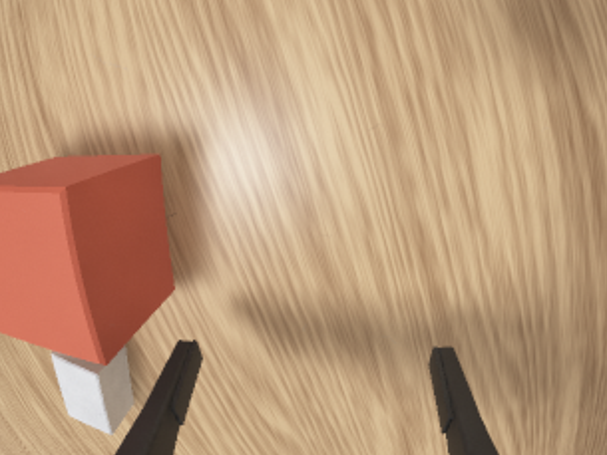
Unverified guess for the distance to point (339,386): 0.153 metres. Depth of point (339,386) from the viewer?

0.157 metres

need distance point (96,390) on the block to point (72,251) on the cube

0.092 metres

